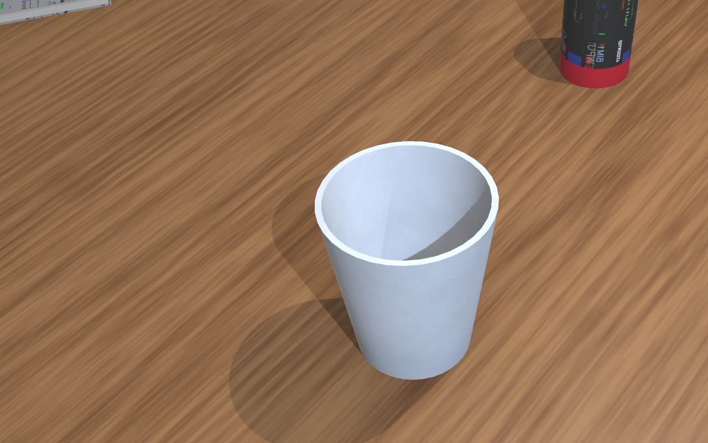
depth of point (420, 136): 61.2 centimeters
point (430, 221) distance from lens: 48.5 centimeters
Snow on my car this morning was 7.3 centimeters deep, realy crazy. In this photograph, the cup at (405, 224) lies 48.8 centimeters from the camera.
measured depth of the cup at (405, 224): 48.8 centimeters
